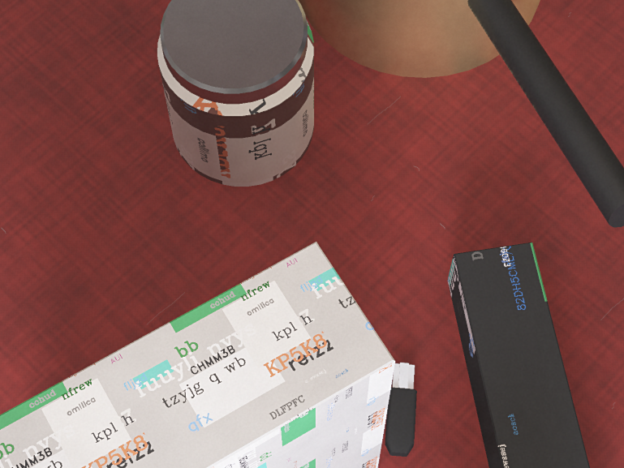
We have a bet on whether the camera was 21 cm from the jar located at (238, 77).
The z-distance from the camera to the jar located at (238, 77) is 70.7 cm.
